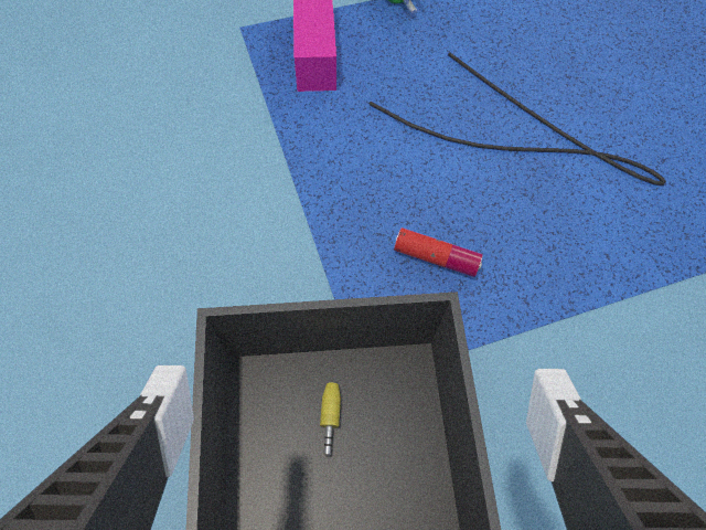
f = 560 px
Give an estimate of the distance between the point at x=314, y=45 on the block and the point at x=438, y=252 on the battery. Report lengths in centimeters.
16.6 cm

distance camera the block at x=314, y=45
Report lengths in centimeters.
37.2 cm

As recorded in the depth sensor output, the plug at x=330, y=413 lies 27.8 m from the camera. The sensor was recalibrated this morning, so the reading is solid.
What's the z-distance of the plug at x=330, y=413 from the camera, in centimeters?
I think there's been a mix-up: it looks like 27.8 cm, not 27.8 m.

